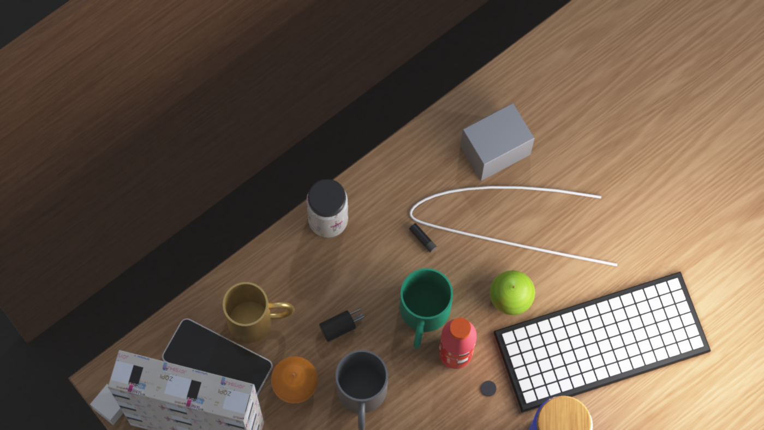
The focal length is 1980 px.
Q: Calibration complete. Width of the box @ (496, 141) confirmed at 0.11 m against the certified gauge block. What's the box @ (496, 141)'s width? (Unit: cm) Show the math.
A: Real size ≈ 11.0 cm, as given
So the width is 11.0 cm.
